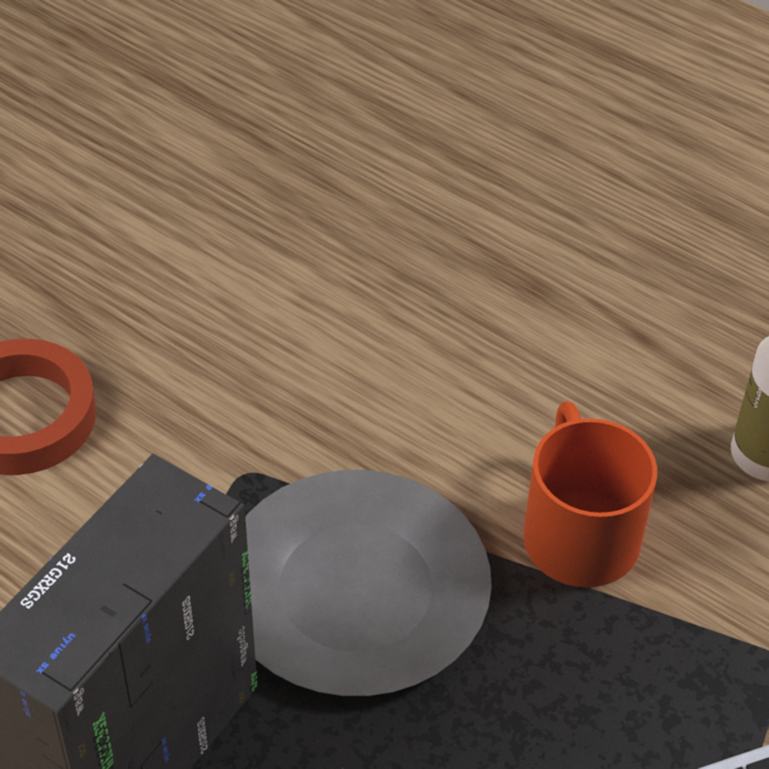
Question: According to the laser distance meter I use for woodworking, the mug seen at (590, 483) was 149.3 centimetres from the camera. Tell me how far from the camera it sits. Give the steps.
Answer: Depth = 149.3 cm (as stated)
There's nothing to calculate: the depth is 149.3 cm.
